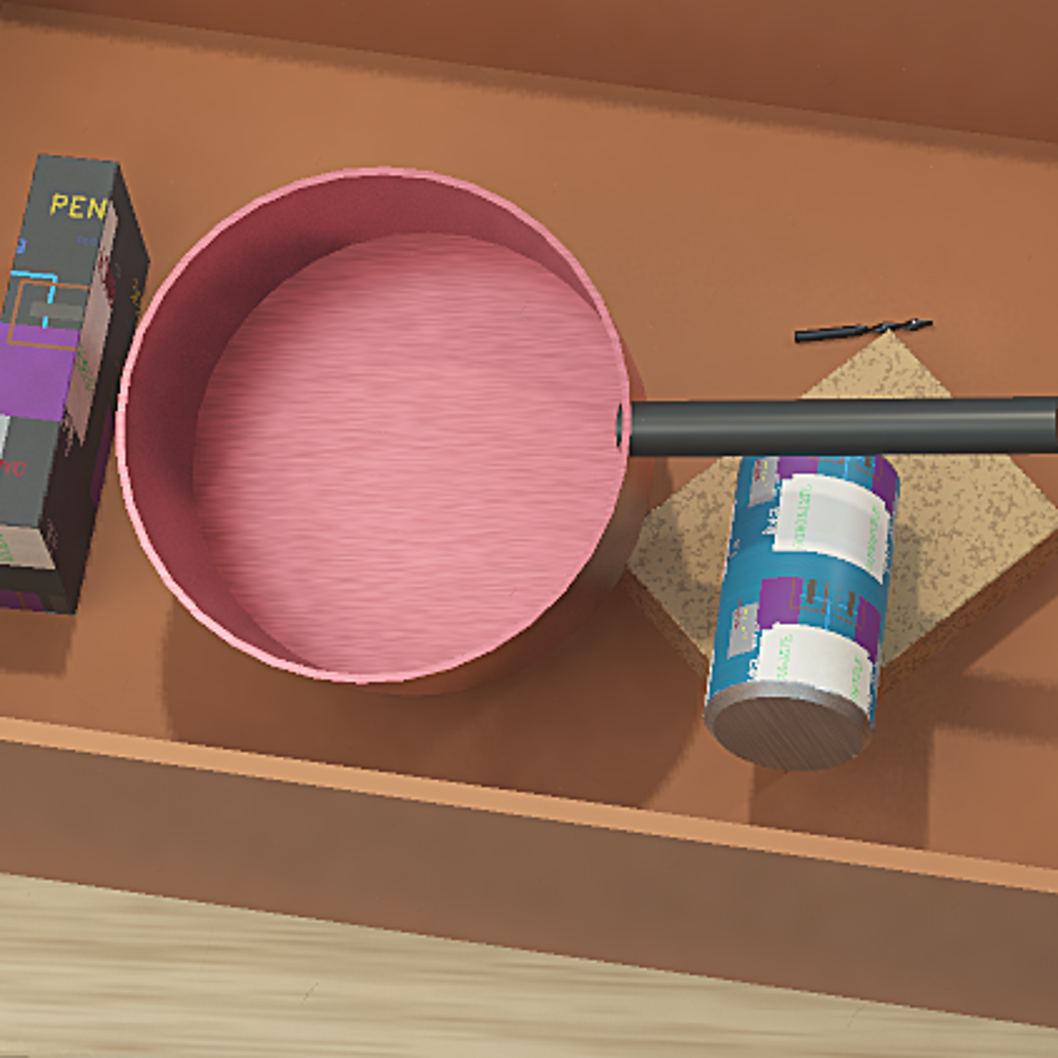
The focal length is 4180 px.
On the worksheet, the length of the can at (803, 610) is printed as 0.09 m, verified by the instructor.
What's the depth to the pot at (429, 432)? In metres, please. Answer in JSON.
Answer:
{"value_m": 1.27}
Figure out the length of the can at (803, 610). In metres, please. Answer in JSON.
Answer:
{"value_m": 0.09}
